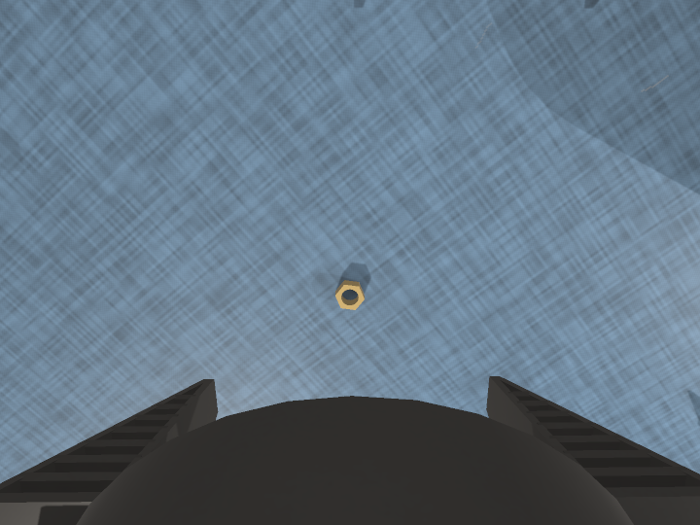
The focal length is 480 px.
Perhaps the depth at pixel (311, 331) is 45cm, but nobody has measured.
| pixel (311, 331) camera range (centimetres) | 19 |
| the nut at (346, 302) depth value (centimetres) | 18 |
